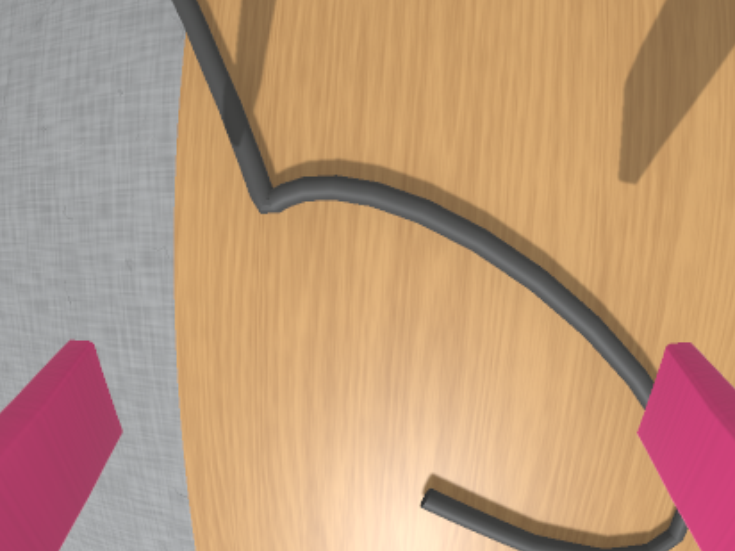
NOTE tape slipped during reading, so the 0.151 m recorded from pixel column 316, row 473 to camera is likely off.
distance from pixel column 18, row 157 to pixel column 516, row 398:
0.187 m
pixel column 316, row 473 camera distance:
0.163 m
